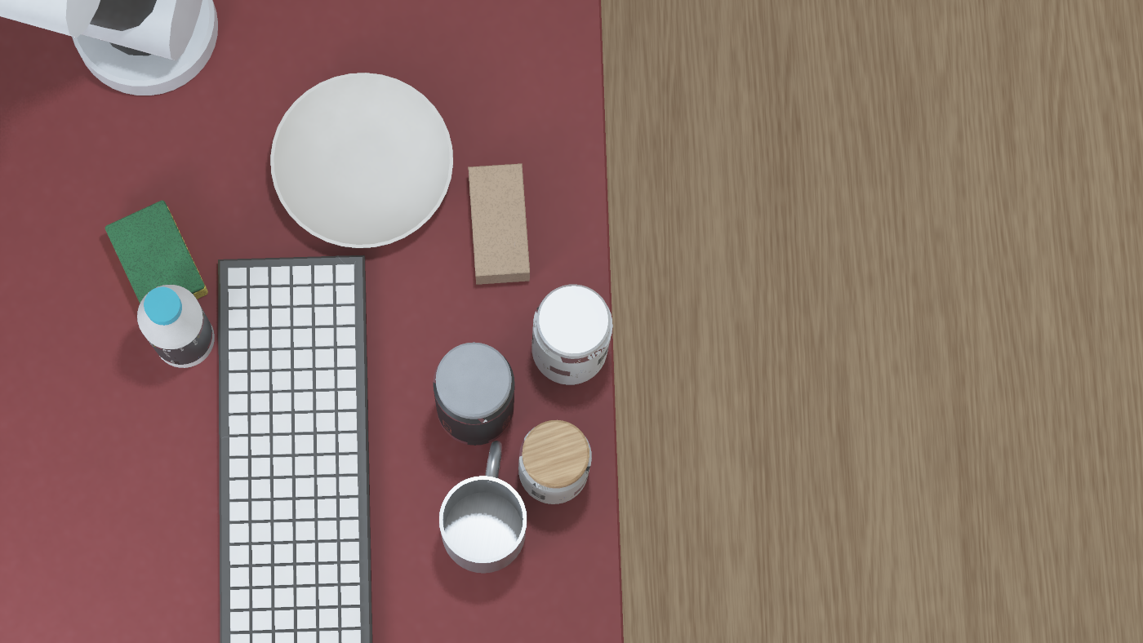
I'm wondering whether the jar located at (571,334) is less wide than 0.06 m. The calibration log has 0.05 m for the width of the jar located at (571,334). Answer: Yes.
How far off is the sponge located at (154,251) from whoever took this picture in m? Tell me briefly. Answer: The depth is 1.55 m.
